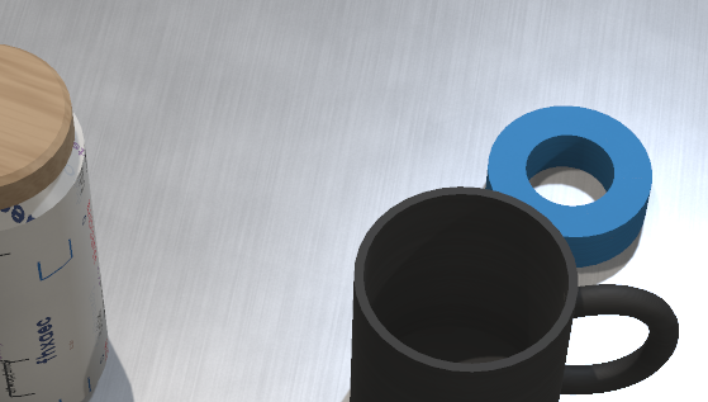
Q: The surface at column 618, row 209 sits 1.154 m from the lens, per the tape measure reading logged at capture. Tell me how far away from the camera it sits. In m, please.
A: 1.154 m.
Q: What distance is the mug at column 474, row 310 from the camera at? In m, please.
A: 1.122 m.
